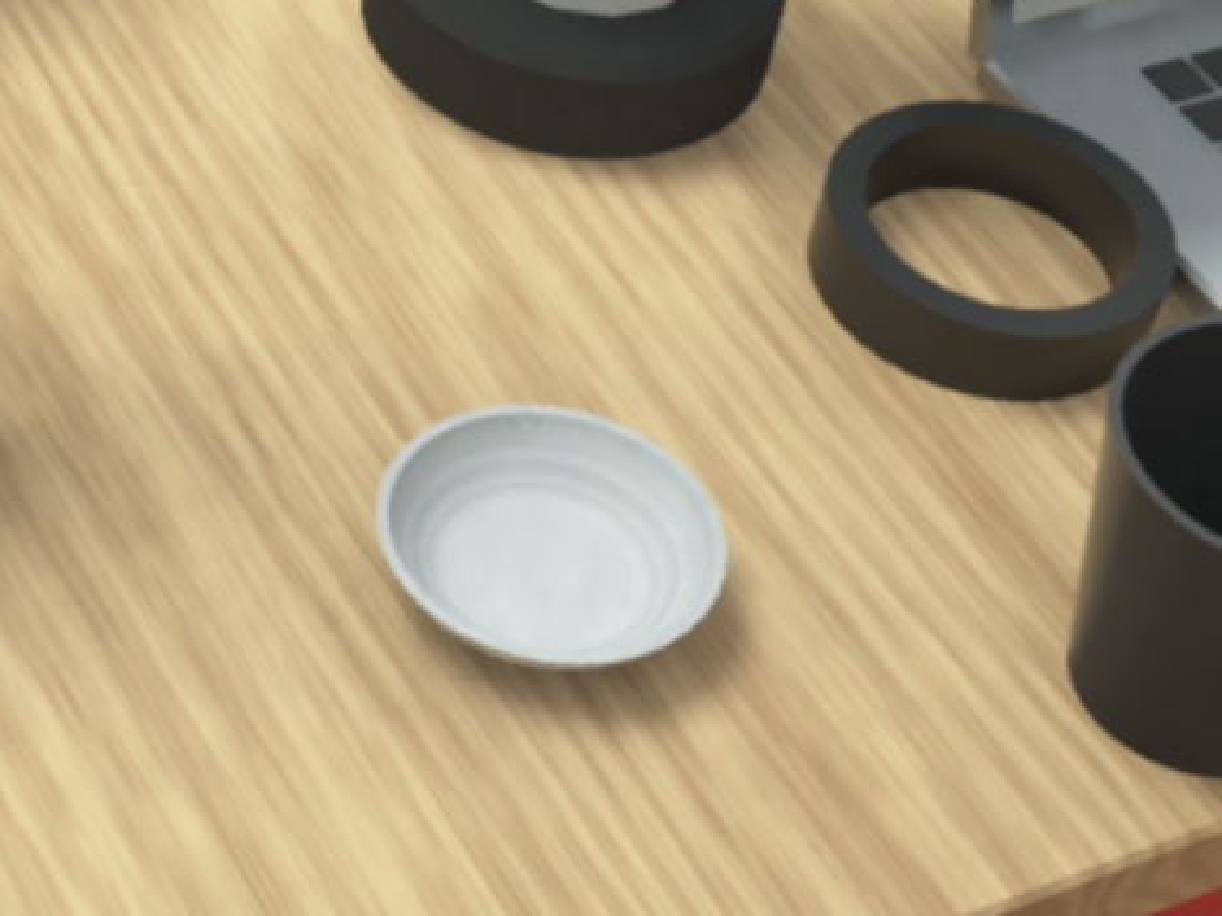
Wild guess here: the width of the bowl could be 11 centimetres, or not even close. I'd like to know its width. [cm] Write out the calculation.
Depth ≈ 81.4 cm
Opposite edges: (380, 537), (722, 537)
Size in the image = 722 - 380 = 342 px
Focal length ≈ 3370 px
Real size = depth × size in the image / focal length = 81.4 × 342 / 3370 = 8.3 cm
